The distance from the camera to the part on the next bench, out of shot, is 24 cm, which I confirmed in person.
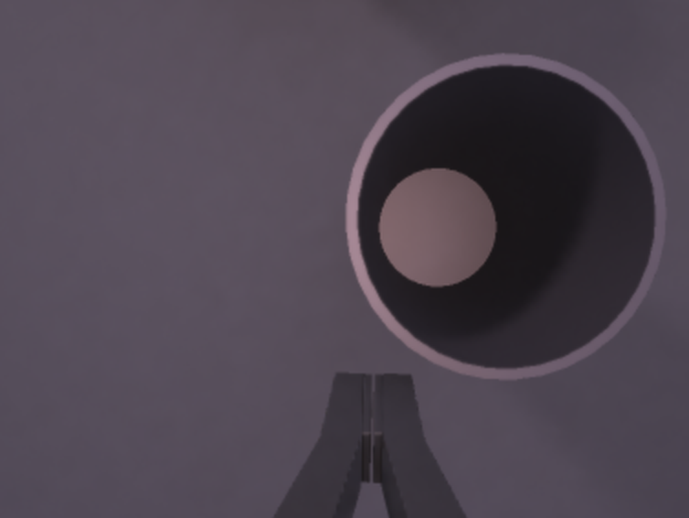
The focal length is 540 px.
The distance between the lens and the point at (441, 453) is 26.3 cm.
